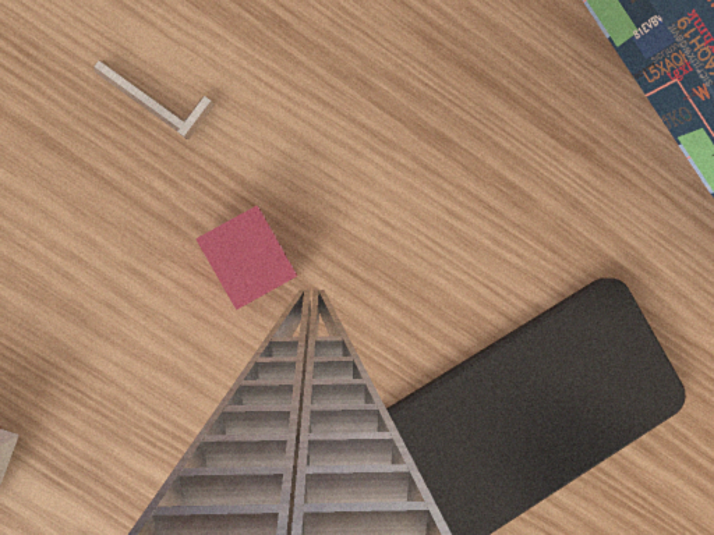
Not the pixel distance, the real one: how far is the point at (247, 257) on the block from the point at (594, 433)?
About 0.168 meters.
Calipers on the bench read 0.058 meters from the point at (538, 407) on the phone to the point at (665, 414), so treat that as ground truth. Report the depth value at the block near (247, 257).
About 0.208 meters.
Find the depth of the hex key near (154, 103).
About 0.219 meters.
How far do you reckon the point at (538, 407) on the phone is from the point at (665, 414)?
0.058 meters.
